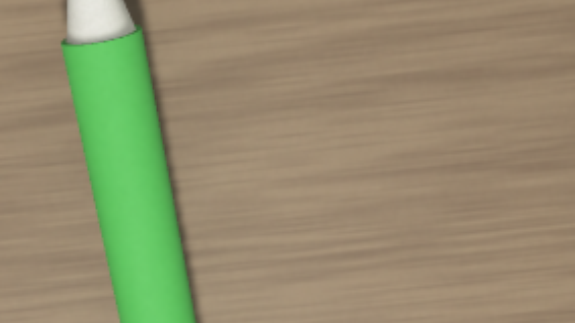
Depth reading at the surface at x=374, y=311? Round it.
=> Around 21cm
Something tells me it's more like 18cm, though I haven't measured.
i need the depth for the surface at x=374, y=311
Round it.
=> Around 21cm
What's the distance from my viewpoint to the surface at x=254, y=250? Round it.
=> Around 20cm
